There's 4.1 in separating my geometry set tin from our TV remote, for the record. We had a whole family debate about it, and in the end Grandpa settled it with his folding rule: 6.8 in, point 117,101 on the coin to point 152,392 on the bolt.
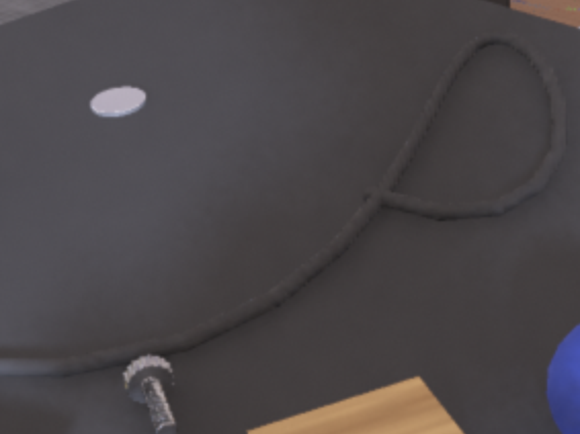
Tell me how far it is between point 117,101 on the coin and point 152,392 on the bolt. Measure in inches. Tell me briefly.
It comes to 6.8 in.
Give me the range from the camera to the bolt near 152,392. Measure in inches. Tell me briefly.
The depth is 8.9 in.
